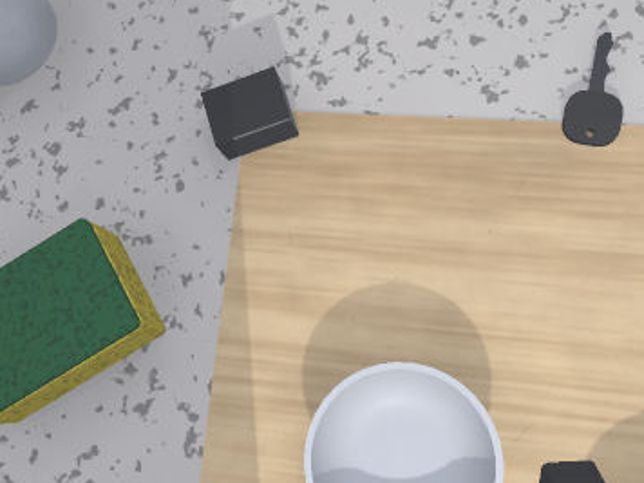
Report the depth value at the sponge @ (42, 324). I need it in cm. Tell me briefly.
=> About 33.8 centimetres.
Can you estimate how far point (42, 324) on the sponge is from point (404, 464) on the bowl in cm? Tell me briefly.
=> ~17.6 centimetres
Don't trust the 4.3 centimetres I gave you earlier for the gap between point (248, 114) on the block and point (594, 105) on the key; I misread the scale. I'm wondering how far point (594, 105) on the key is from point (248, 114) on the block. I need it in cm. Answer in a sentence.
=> My estimate is 16.4 centimetres.
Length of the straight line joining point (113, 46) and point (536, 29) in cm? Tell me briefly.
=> Roughly 22.3 centimetres in a straight line.
